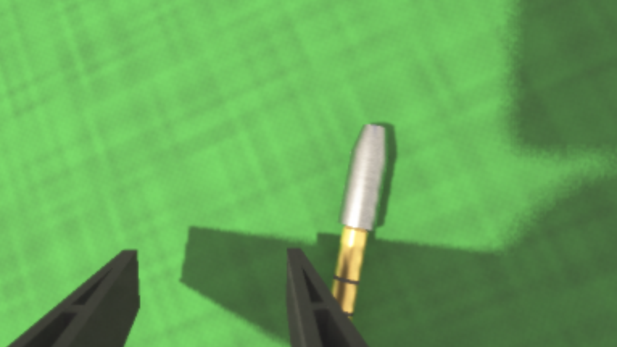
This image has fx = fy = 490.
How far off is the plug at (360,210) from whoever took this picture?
119 millimetres
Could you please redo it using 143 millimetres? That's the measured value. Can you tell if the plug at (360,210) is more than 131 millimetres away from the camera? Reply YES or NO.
YES
